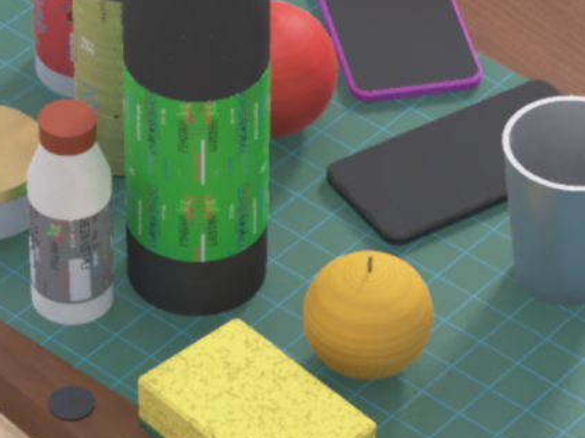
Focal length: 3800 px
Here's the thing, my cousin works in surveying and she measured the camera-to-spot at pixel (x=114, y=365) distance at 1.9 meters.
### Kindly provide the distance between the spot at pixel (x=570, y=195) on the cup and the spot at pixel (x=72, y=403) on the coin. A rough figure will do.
It comes to 0.3 meters.

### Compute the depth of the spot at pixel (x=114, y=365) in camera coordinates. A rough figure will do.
Depth: 1.9 meters.

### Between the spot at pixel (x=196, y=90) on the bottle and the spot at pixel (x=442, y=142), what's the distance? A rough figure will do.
Straight line: 0.2 meters.

